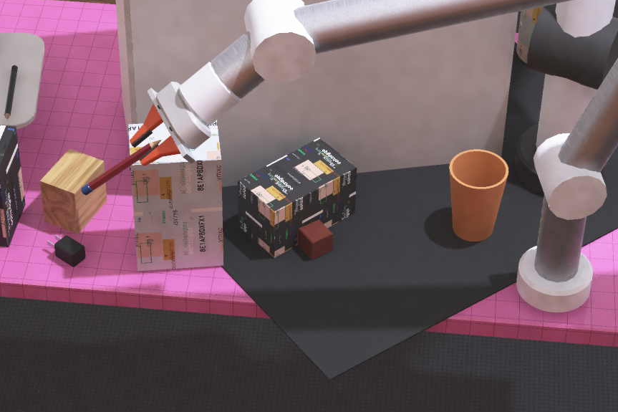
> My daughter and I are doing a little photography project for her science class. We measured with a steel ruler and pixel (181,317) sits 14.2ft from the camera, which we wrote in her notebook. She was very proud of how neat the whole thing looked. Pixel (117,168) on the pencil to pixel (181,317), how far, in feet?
6.2ft
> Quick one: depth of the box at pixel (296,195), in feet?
9.1ft
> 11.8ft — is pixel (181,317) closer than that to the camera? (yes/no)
no
